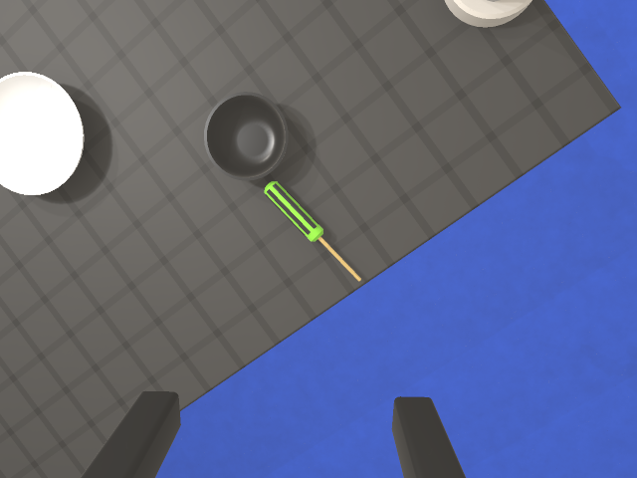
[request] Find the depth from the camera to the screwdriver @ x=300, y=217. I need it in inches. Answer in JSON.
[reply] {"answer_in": 15.3}
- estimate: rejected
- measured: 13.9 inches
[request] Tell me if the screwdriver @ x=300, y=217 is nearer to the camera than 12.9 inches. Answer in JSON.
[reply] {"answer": false}
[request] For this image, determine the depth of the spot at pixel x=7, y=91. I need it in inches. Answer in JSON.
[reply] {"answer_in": 14.8}
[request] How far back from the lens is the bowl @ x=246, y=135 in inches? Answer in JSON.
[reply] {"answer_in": 14.4}
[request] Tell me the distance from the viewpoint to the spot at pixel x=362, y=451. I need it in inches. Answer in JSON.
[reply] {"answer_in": 51.2}
